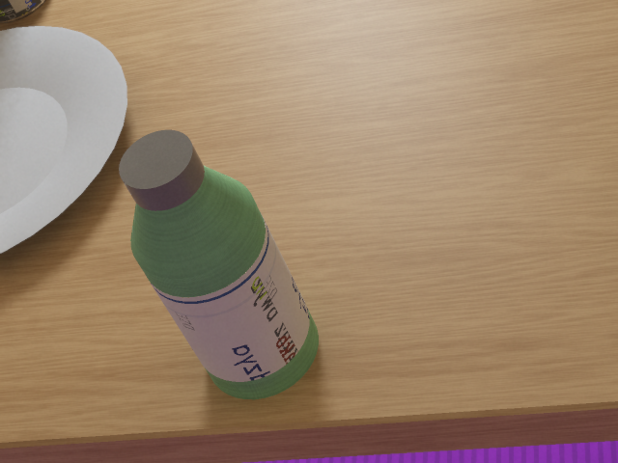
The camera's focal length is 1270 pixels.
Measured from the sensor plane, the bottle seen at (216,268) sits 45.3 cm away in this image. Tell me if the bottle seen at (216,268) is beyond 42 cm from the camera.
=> yes
